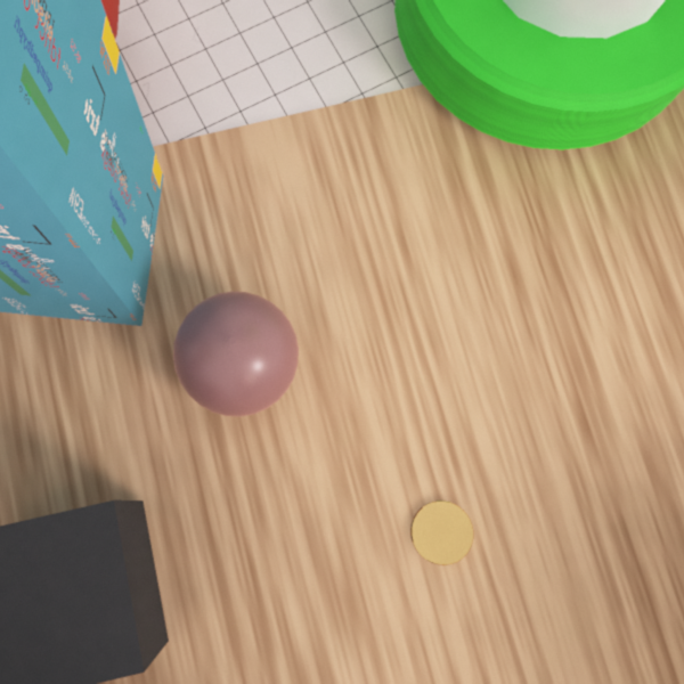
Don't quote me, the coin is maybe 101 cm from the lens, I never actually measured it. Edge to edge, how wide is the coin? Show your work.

Distance ≈ 24.6 cm
Opposite edges: (414, 546), (469, 519)
Size in pixels = sqrt((469 - 414)^2 + (546 - 519)^2) = 61 px
Focal length ≈ 750 px
Physical size = distance * size in pixels / focal length = 24.6 * 61 / 750 = 2.0 cm
